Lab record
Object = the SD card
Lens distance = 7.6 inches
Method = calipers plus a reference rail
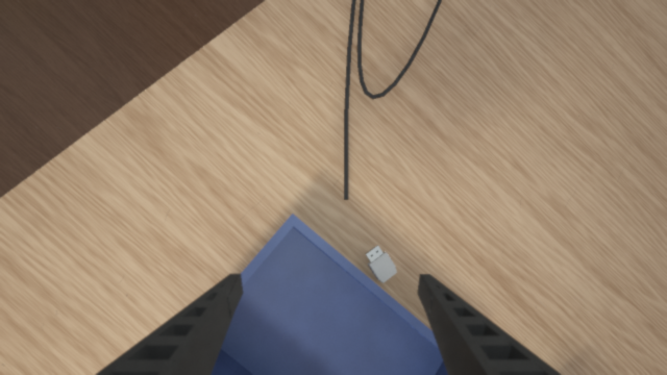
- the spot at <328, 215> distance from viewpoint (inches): 9.4
